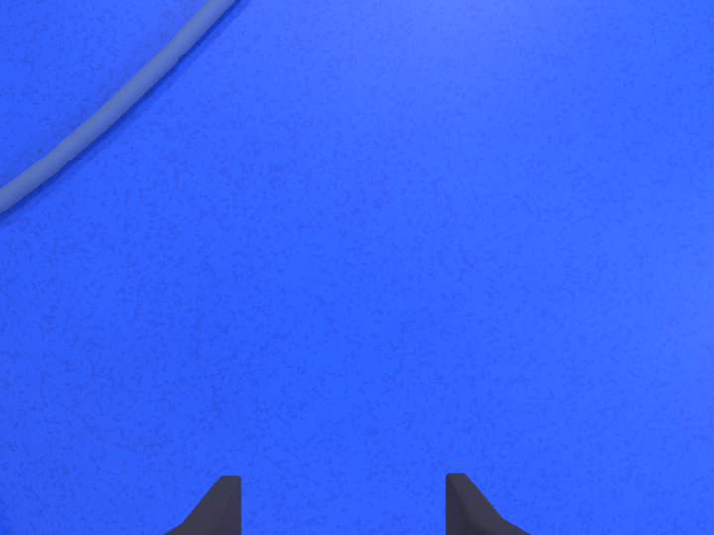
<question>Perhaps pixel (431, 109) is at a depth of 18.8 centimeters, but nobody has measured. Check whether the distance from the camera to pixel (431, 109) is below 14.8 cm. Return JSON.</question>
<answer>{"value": false}</answer>
